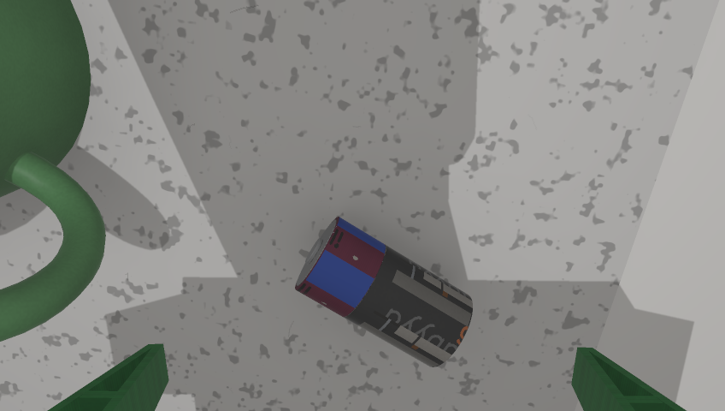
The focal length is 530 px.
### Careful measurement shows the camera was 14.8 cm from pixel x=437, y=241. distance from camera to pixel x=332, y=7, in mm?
129 millimetres

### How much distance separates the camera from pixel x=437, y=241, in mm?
148 millimetres

